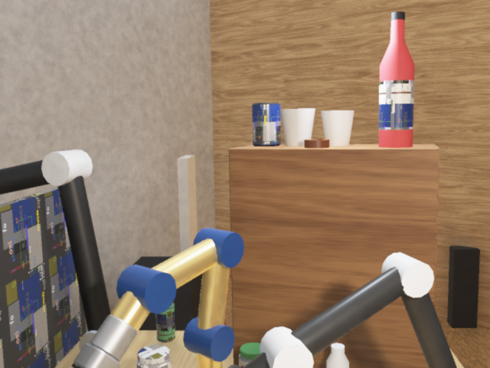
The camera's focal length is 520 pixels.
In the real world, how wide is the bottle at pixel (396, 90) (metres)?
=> 0.073 metres
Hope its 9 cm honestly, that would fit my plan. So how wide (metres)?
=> 0.073 metres
